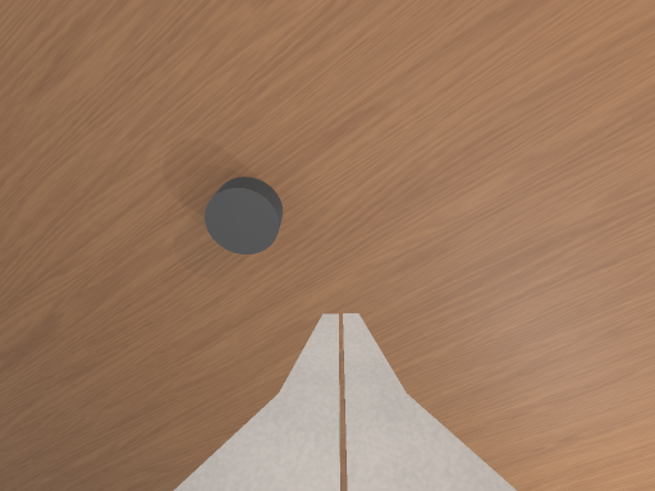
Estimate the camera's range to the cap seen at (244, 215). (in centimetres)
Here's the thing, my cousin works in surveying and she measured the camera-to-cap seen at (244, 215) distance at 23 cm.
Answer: 23 cm
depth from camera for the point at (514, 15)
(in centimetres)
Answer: 19.3 cm
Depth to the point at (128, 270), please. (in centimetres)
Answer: 27.9 cm
